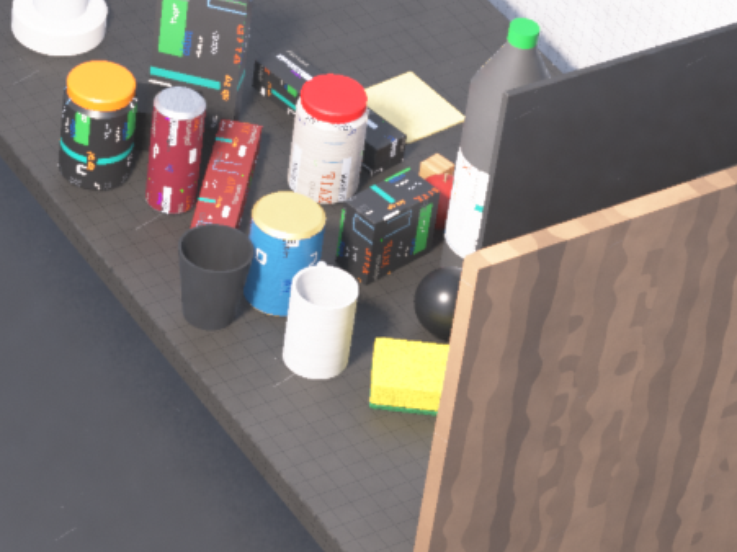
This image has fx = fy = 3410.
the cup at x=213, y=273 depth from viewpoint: 3.36 m
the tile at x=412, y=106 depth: 3.74 m
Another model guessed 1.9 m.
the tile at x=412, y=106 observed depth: 3.74 m
